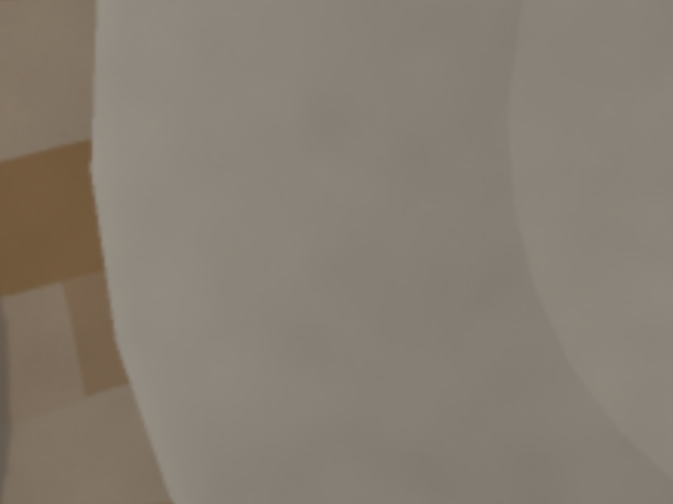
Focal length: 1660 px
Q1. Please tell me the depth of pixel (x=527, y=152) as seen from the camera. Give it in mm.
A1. 214 mm

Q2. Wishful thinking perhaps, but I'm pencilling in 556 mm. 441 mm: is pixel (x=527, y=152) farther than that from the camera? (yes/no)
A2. no

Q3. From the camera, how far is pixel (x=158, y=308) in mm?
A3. 196 mm

